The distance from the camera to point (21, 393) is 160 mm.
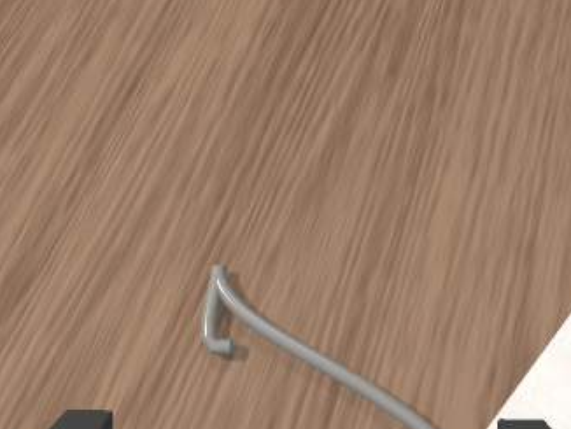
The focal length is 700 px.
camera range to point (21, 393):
160 mm
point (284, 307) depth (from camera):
160 mm
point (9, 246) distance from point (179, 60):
67 mm
